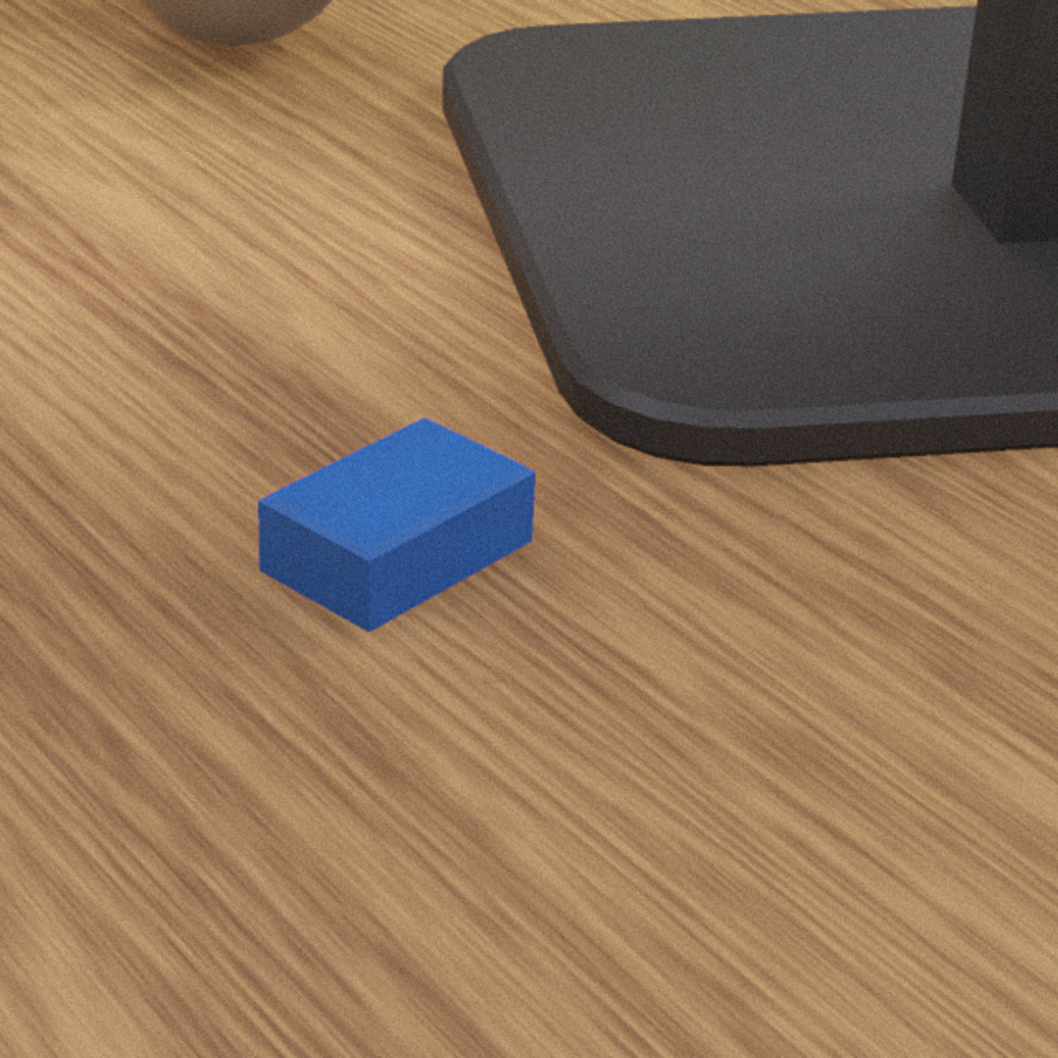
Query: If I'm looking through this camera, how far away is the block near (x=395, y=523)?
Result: Maybe 35.2 centimetres.
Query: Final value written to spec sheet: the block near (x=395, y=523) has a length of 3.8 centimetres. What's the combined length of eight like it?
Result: It works out to 30.4 centimetres.
